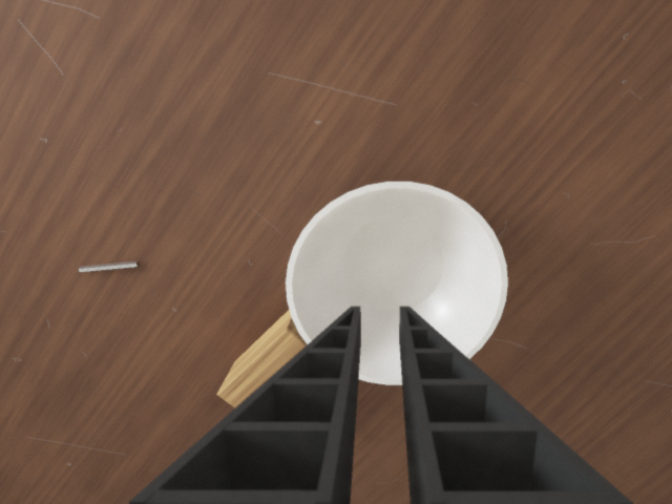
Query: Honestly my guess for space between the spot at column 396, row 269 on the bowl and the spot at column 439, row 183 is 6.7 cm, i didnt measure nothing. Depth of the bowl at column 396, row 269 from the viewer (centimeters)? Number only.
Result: 24.2
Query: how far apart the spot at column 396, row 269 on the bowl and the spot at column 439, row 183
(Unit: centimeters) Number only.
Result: 5.5
